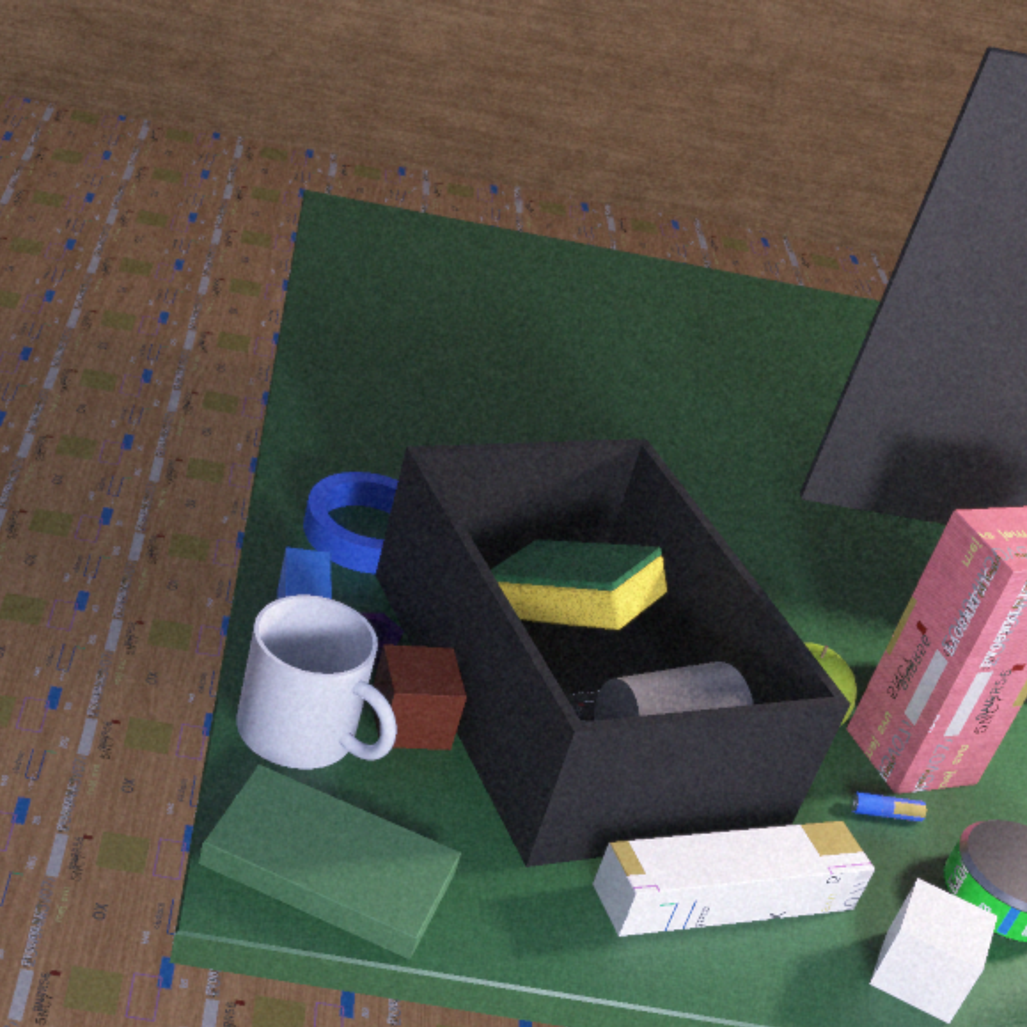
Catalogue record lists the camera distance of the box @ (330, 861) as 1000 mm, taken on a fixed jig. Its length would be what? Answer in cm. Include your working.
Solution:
Depth ≈ 100.0 cm, as given
Edges: (225, 811), (437, 907)
Size in the image = √((437 - 225)² + (907 - 811)²) = 233 px
Focal length ≈ 1700 px
Actual size = depth · size in the image / focal length = 100.0 · 233 / 1700 = 13.7 cm
